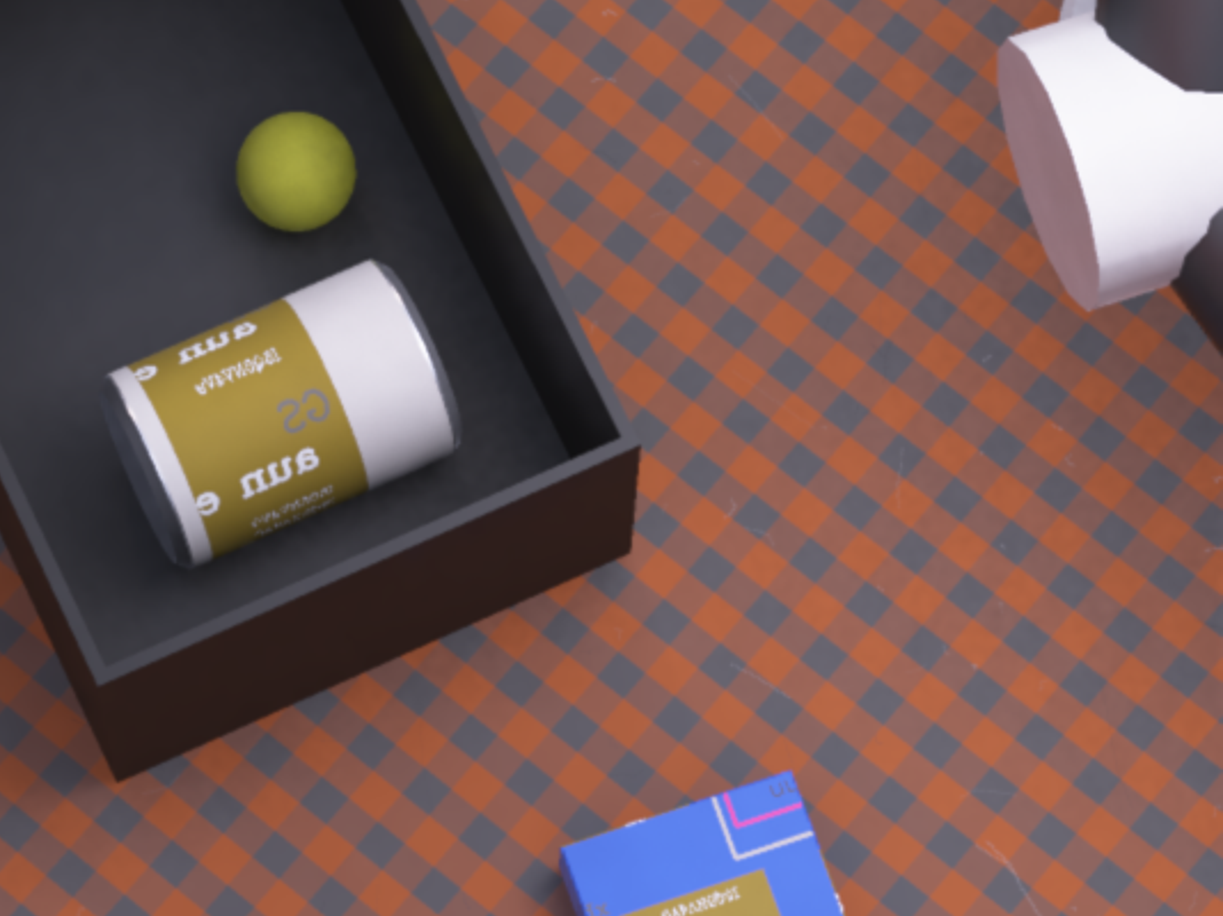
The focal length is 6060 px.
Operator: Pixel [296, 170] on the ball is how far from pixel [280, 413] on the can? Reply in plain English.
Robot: Close to 0.11 m.
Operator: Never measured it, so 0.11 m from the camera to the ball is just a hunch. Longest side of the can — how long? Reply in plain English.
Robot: Roughly 0.11 m.
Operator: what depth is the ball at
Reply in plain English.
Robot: Depth: 2.15 m.
